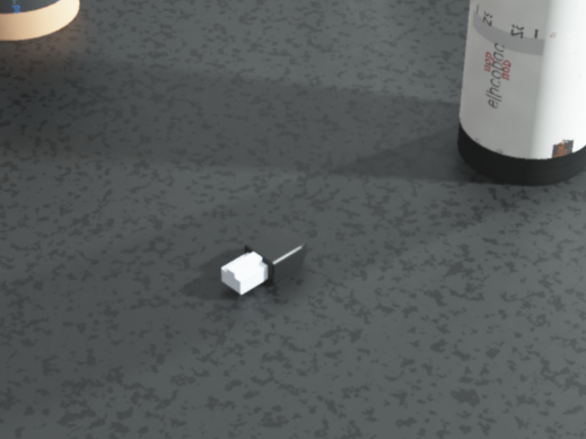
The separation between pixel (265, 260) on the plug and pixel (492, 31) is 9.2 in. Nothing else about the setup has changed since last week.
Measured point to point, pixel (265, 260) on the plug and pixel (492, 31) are 9.2 in apart.
